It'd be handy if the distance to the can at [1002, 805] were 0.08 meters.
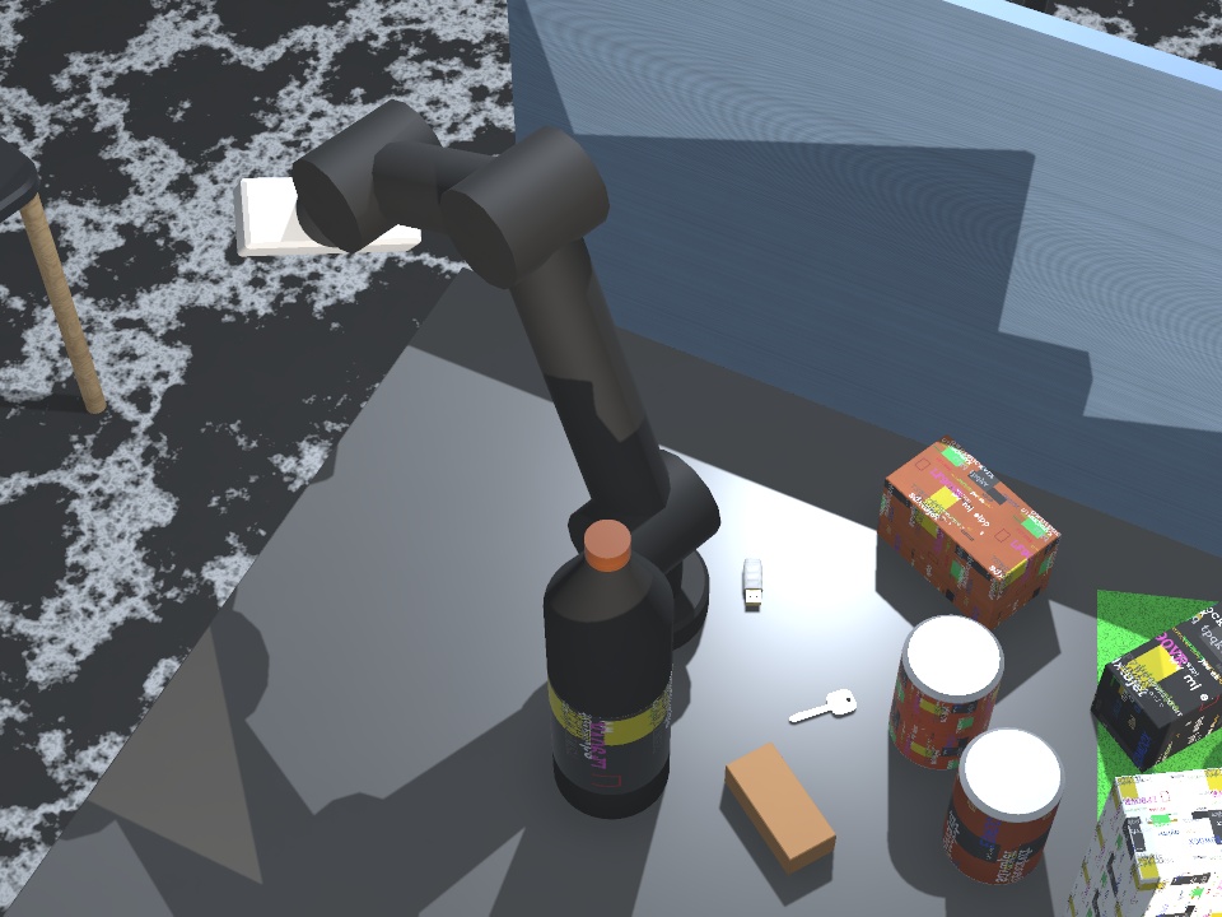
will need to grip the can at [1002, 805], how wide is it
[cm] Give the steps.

Depth ≈ 152.3 cm
Edge pixels: (953, 789), (1052, 822)
Size in the image = √((1052 - 953)² + (822 - 789)²) = 104 px
Focal length ≈ 2180 px
Actual size = depth · size in the image / focal length = 152.3 · 104 / 2180 = 7.3 cm
